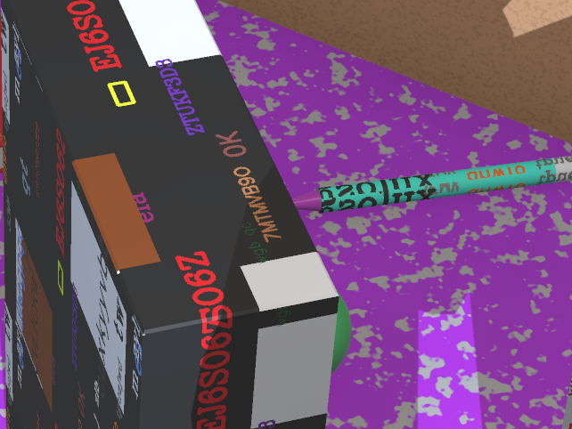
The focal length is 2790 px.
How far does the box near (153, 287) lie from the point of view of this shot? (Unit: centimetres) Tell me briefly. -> It's about 76.4 centimeters away.
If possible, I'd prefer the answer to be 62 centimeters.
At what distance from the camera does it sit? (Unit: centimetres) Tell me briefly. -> Around 76.4 centimeters.
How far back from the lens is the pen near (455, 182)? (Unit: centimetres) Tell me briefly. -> The pen near (455, 182) sits about 109.6 centimeters away.
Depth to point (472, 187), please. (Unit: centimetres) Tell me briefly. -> 109.8 centimeters from the camera.
